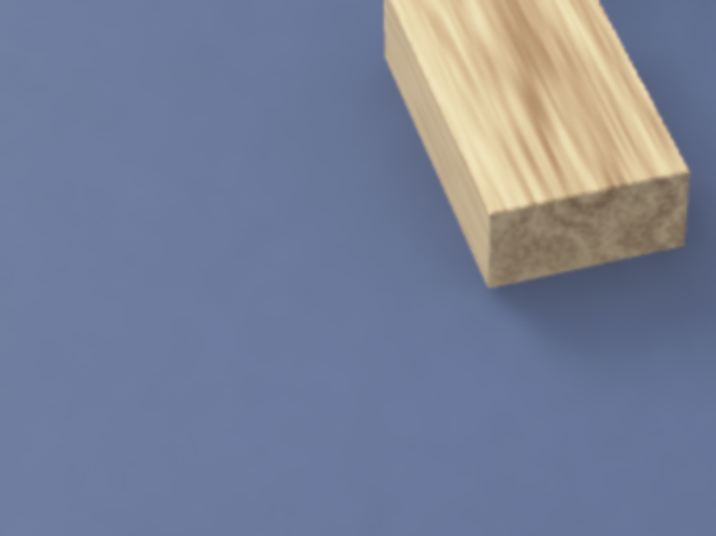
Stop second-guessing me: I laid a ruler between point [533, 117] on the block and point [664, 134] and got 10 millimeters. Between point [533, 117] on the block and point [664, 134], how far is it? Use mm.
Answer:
10 millimetres
